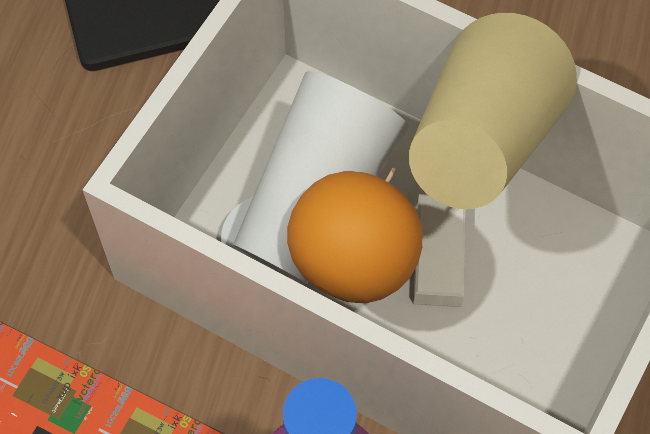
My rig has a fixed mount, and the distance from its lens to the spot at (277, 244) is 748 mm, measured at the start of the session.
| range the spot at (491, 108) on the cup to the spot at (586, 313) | 193 mm |
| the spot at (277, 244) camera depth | 748 mm |
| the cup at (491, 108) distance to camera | 678 mm |
